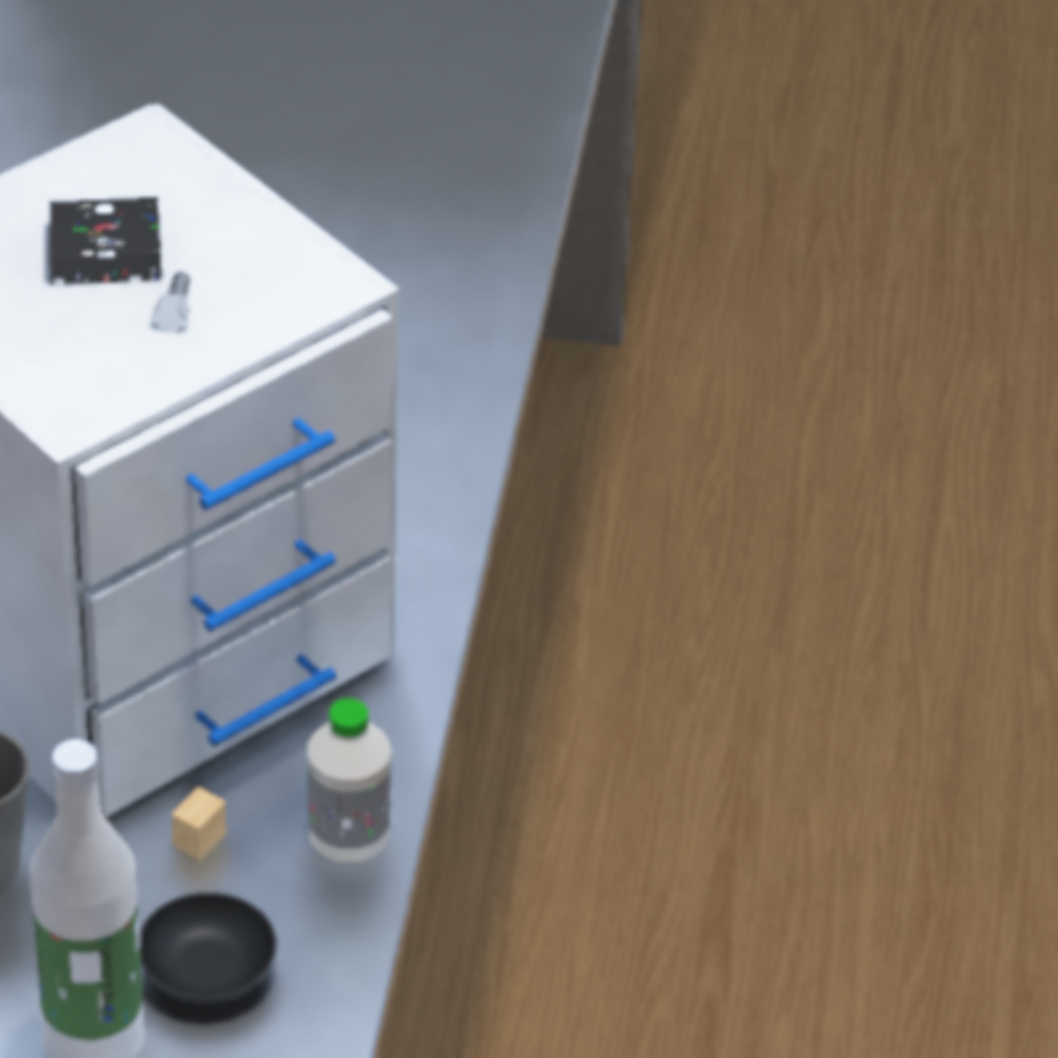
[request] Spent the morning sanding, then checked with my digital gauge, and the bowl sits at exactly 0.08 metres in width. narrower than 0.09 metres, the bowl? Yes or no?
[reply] Yes
